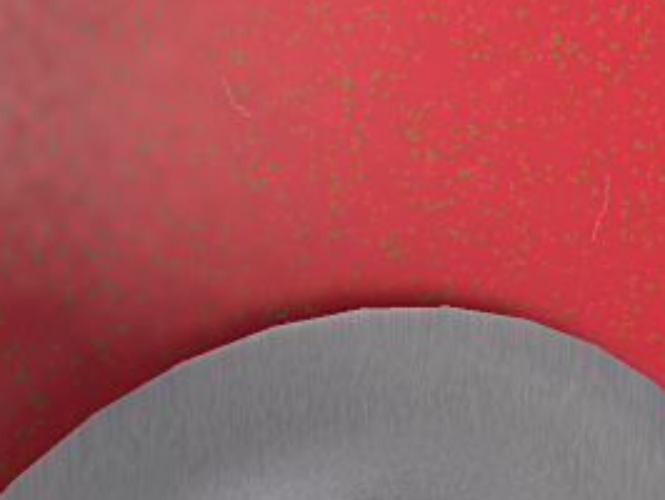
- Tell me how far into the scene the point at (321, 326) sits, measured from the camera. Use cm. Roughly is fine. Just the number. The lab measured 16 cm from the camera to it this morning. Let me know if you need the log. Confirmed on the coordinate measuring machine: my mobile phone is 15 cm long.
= 16
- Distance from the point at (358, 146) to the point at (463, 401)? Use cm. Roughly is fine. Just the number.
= 4
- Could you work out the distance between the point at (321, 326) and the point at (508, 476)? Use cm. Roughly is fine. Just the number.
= 4
